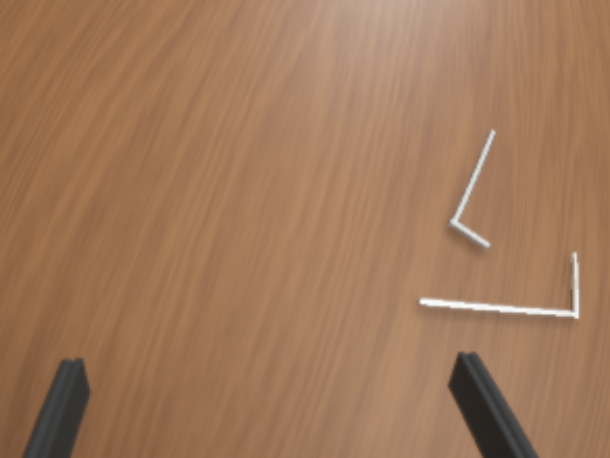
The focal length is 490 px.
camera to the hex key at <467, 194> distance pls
209 mm
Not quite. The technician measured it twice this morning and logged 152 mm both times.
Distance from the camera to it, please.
152 mm
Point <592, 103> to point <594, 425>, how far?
125 mm
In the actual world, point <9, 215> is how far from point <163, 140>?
53 mm
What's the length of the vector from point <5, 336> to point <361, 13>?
162 mm
